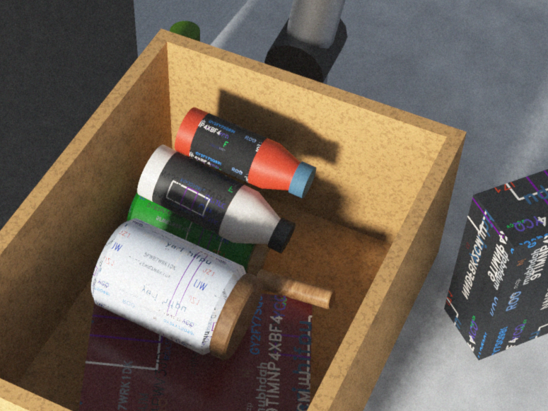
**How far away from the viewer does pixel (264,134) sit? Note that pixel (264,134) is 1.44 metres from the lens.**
1.44 metres

